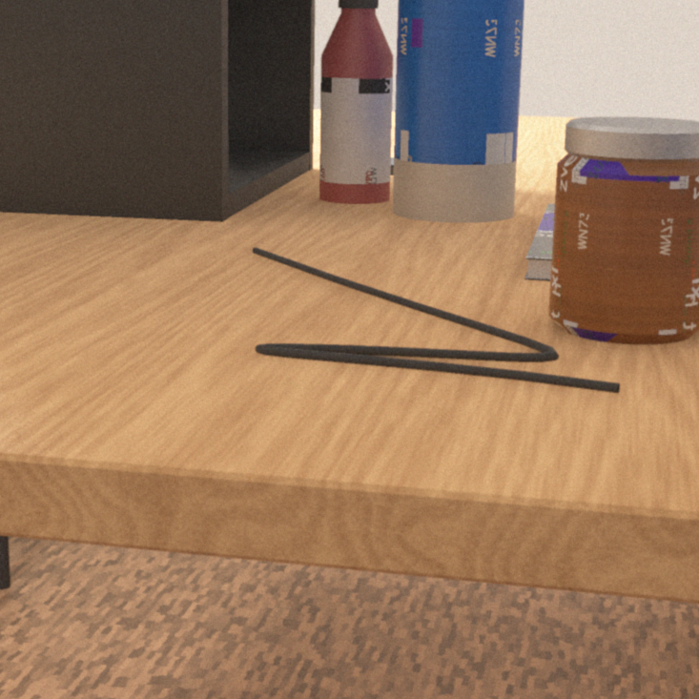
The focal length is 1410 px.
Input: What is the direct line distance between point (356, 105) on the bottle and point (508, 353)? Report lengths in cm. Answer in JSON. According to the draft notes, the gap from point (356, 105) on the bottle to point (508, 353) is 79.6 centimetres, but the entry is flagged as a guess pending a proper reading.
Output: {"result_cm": 48.1}
